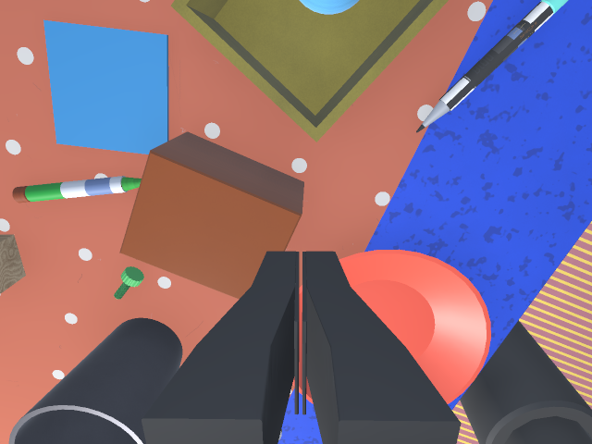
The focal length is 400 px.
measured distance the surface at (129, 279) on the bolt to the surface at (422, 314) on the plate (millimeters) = 208
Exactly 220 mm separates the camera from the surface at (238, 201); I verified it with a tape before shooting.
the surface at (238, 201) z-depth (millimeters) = 220
